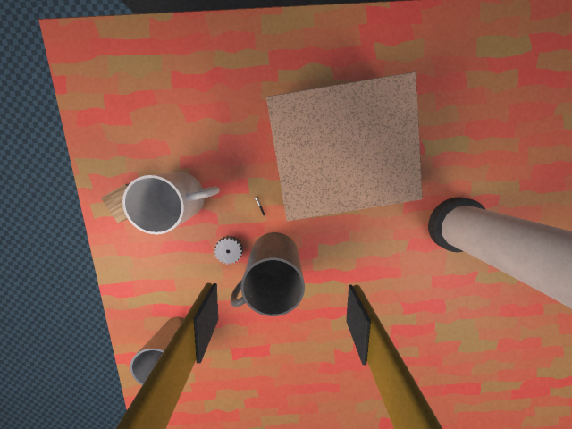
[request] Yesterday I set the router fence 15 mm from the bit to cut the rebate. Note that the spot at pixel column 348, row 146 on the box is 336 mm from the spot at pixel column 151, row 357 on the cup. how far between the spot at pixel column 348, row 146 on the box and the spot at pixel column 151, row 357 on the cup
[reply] 336 mm
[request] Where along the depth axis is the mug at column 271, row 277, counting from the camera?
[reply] 336 mm
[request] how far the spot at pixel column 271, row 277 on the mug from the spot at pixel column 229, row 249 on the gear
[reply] 66 mm
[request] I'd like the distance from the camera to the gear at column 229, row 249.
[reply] 319 mm
